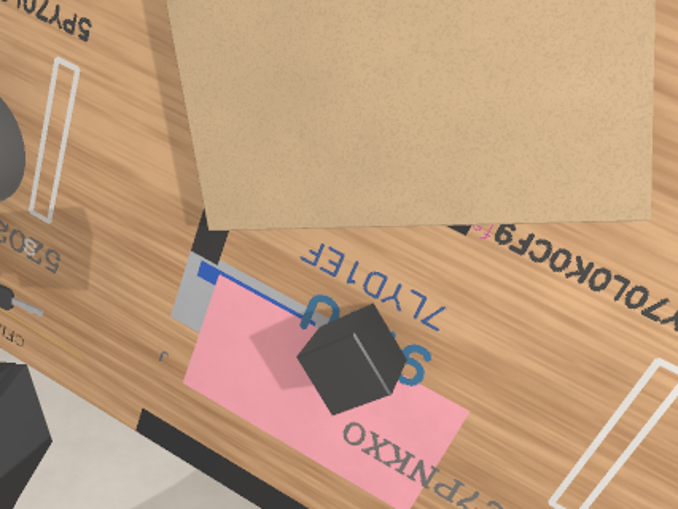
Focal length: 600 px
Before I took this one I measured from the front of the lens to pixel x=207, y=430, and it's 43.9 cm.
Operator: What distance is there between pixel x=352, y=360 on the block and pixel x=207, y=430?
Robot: The distance from pixel x=352, y=360 on the block to pixel x=207, y=430 is 16.5 cm.
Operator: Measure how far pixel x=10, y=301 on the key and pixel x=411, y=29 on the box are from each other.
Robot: A straight line from pixel x=10, y=301 on the key to pixel x=411, y=29 on the box would be 36.6 cm long.
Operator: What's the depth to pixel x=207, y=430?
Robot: Relative to the camera, pixel x=207, y=430 sits at a depth of 43.9 cm.
